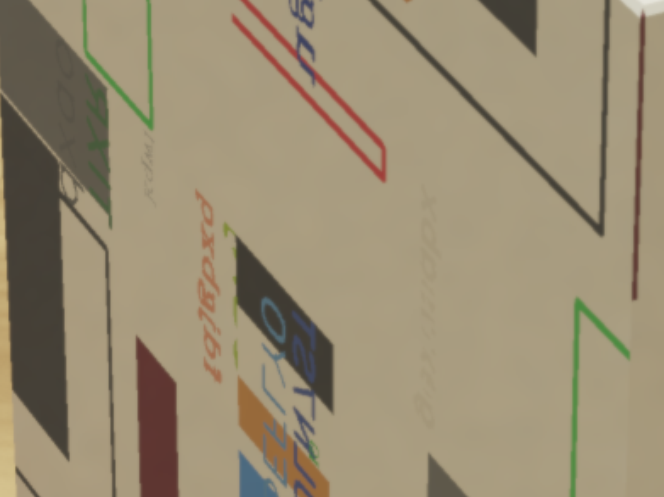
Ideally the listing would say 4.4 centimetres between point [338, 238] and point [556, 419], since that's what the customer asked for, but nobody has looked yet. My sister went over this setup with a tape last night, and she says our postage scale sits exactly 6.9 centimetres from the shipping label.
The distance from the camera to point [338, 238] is 61.9 centimetres.
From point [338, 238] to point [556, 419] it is 5.1 centimetres.
